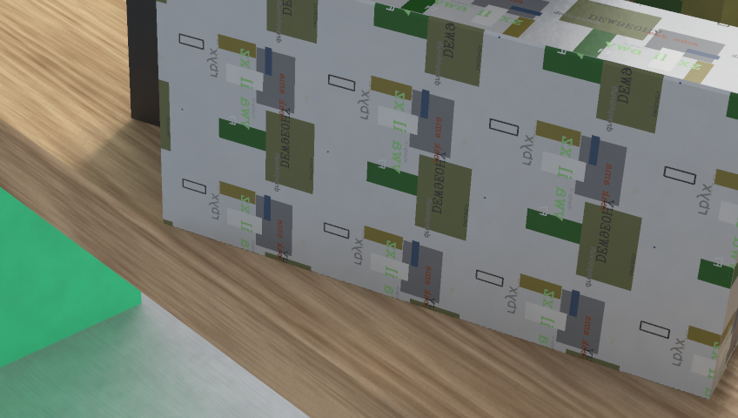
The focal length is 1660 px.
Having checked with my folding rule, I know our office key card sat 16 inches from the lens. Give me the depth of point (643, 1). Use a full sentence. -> Relative to the camera, point (643, 1) sits at a depth of 25.9 inches.
